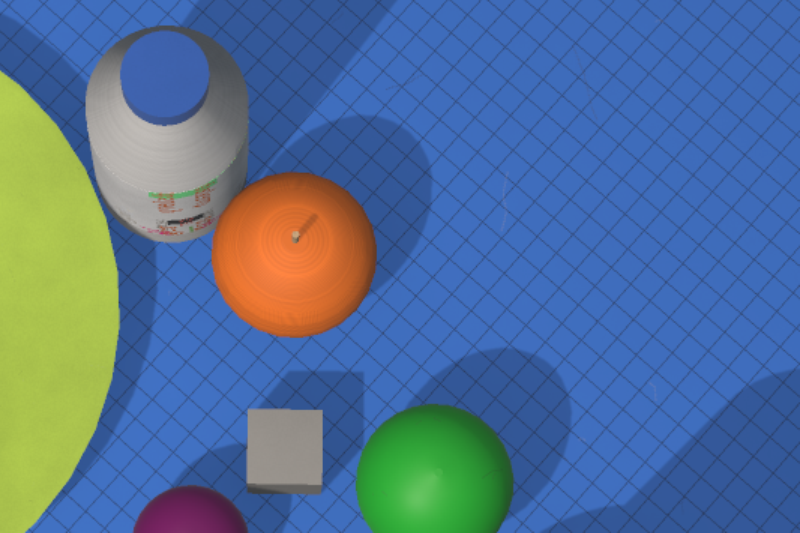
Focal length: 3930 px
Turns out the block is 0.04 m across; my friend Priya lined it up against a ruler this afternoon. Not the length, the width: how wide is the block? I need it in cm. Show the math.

True size ≈ 4.0 cm (your figure)
Answer: 4.0 cm
